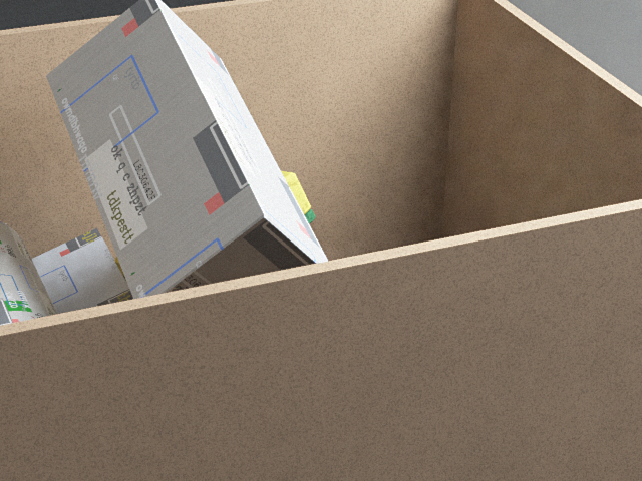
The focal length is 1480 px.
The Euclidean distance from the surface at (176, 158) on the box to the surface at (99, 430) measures 0.15 metres.
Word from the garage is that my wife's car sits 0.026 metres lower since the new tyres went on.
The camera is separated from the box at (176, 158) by 0.69 metres.
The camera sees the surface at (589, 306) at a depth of 0.68 metres.
